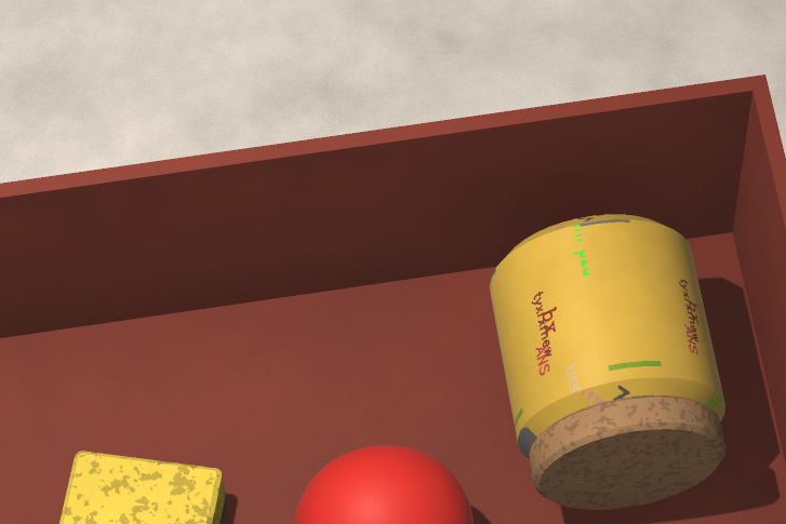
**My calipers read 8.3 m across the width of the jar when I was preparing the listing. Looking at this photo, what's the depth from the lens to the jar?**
Roughly 113.1 cm from the viewpoint.

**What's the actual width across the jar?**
I think there's been a mix-up: it looks like 8.3 cm, not 8.3 m.

